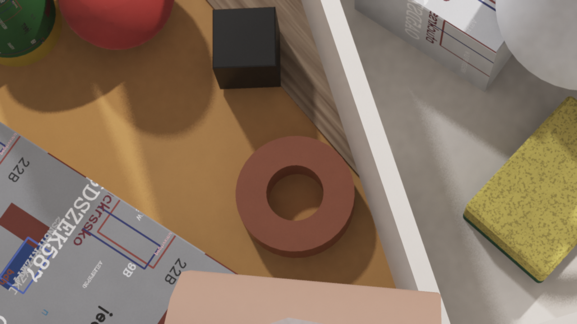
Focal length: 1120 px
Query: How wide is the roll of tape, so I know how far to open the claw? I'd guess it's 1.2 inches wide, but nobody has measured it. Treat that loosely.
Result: 2.6 inches.
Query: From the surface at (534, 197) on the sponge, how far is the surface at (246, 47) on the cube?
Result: 7 inches.
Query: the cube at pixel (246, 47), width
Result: 1.5 inches.
